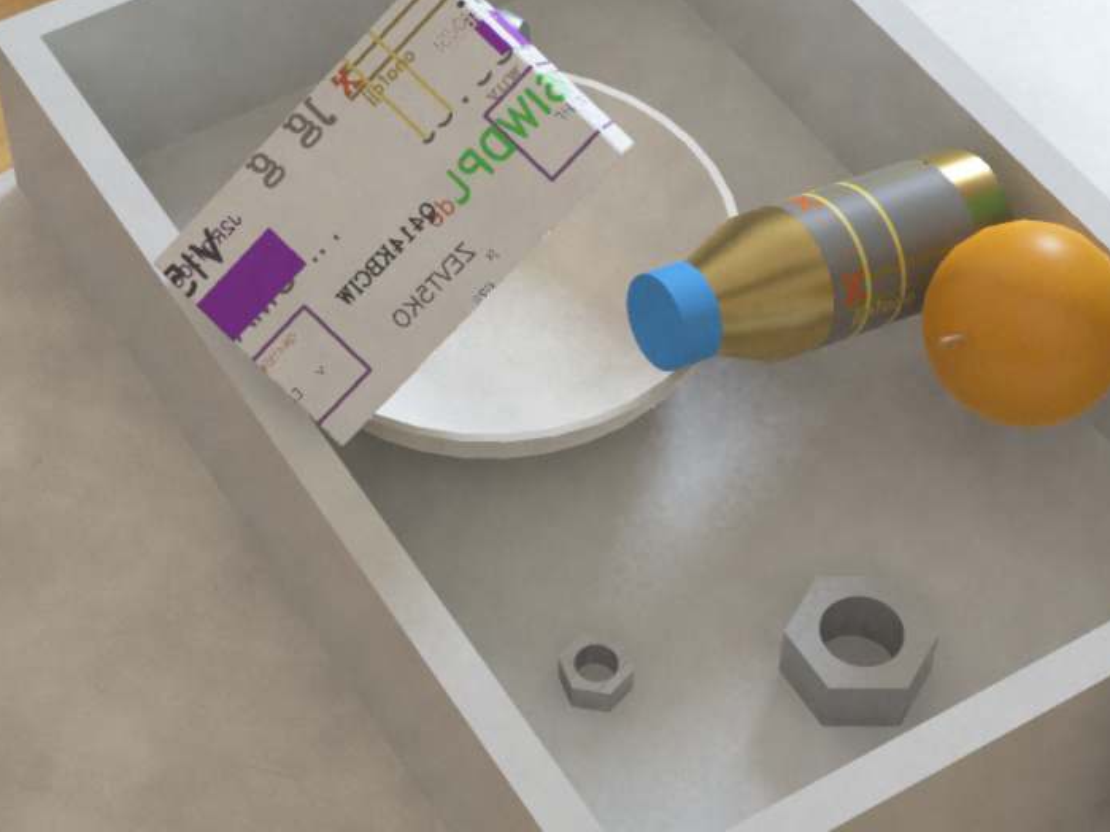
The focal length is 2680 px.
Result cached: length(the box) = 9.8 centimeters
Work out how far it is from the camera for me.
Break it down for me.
Real span = 9.8 cm (as stated)
Opposite edges: (244, 353), (536, 49)
Span in pixels = sqrt((536 - 244)^2 + (353 - 49)^2) = 422 px
Depth = focal length * real span / span in pixels = 2680 * 9.8 / 422 = 62.2 cm
